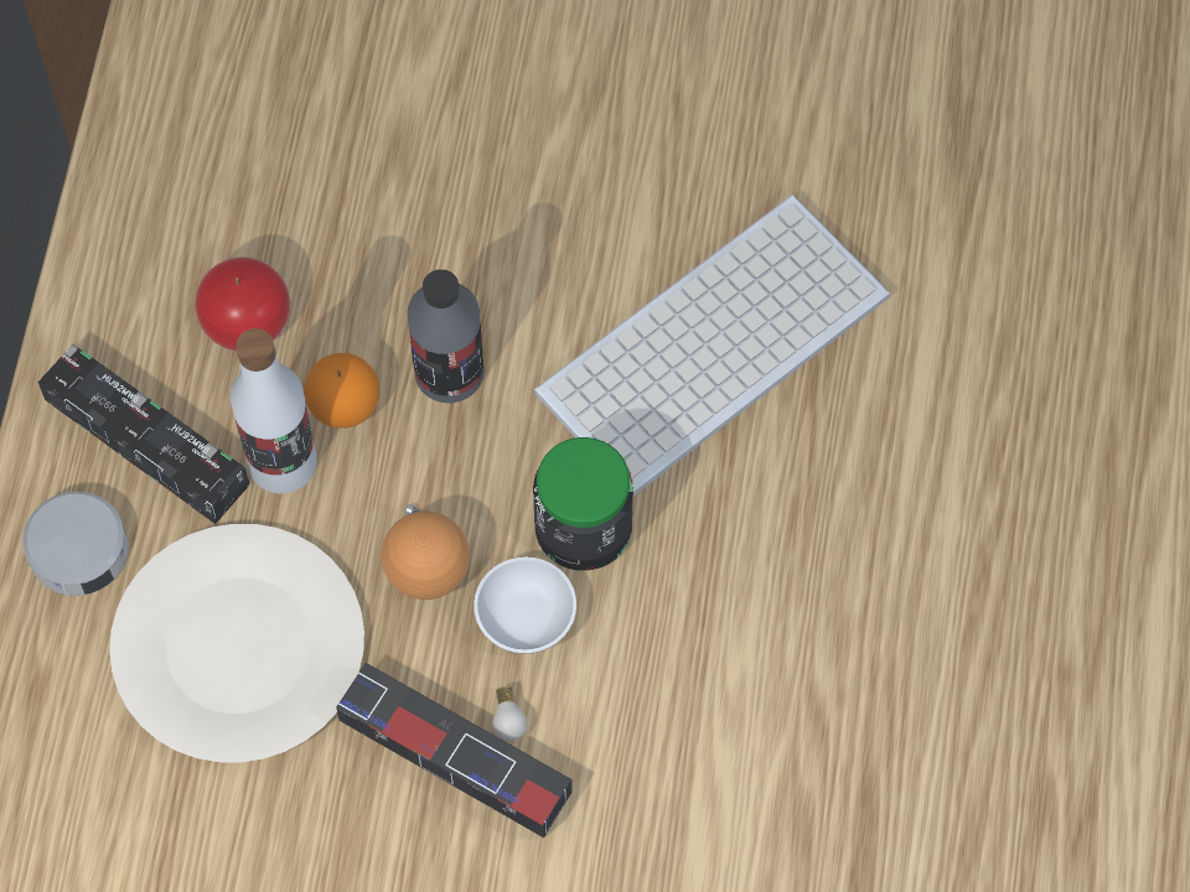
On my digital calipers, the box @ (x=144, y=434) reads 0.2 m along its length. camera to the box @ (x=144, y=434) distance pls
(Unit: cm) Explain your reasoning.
True span = 20.0 cm, as given
Edge pixels: (52, 366), (235, 499)
Apparent span = sqrt((235 - 52)^2 + (499 - 366)^2) = 226 px
Focal length ≈ 2950 px
Distance from the camera = focal length * true span / apparent span = 2950 * 20.0 / 226 = 261.1 cm
